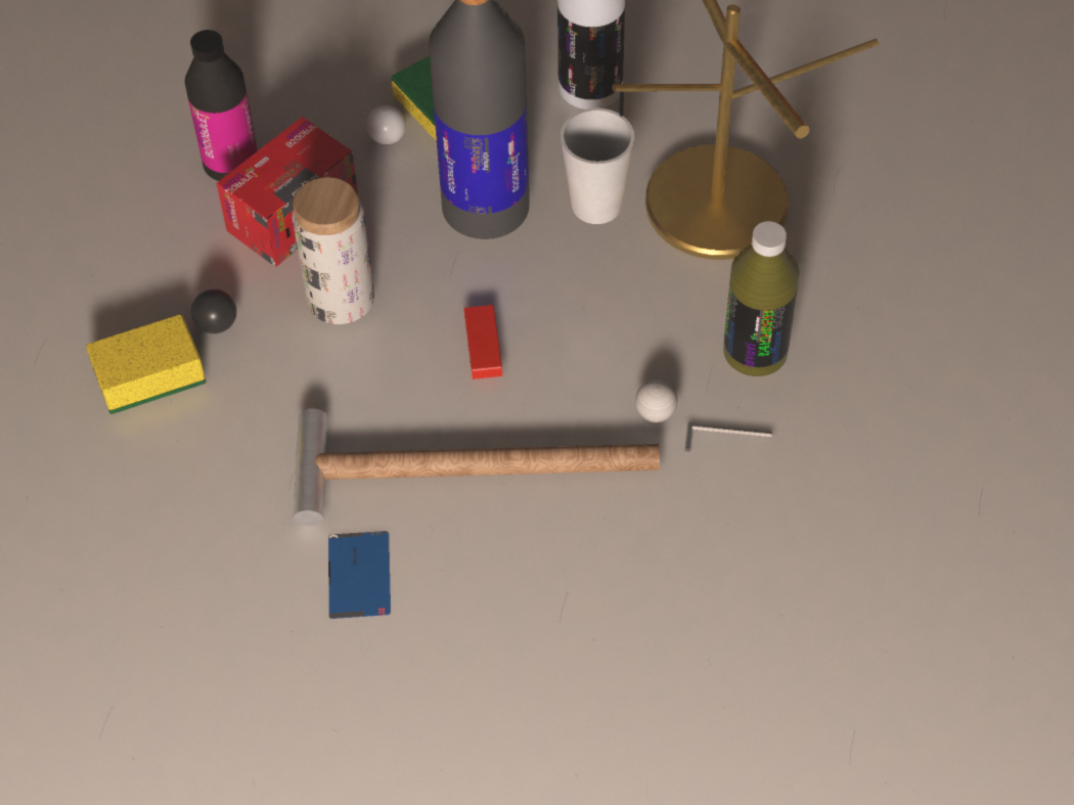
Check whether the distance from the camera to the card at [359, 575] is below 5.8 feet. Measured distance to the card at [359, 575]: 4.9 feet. yep
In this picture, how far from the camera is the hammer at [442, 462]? It's 5 feet away.
